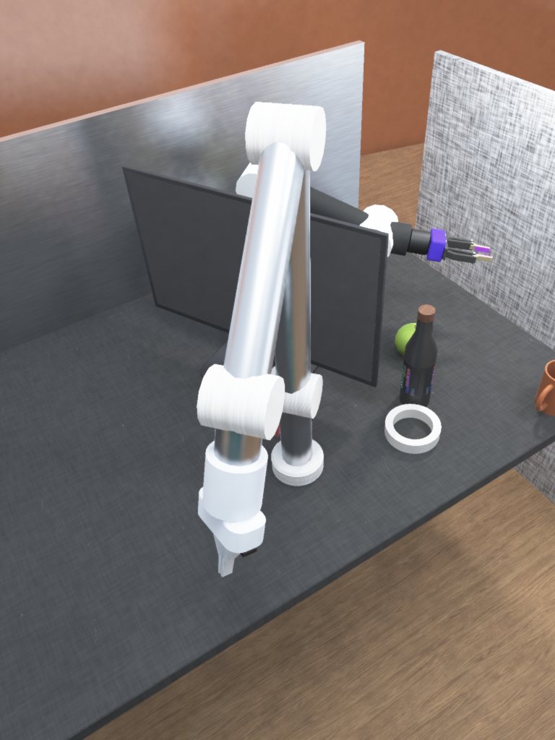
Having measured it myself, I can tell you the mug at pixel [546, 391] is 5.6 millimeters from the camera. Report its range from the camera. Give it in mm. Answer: It looks closer to 1167 millimeters, so I'd double-check that 5.6 millimeters.
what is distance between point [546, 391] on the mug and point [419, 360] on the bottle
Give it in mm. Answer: about 245 millimeters
